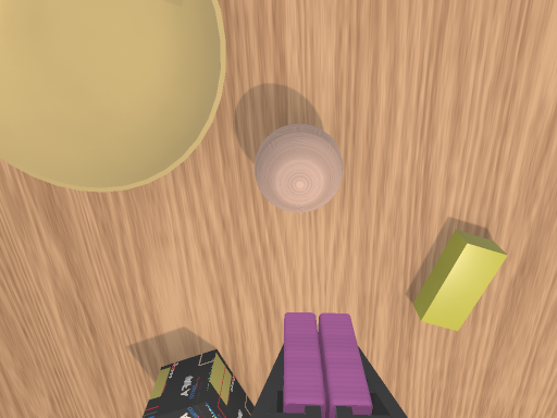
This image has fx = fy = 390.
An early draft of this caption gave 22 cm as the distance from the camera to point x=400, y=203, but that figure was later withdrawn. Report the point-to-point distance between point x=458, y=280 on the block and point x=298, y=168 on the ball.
About 16.1 cm apart.
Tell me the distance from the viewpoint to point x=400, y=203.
That's 28.8 cm.
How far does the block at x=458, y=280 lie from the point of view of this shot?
The block at x=458, y=280 sits about 29 cm away.
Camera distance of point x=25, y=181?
Its depth is about 28.7 cm.
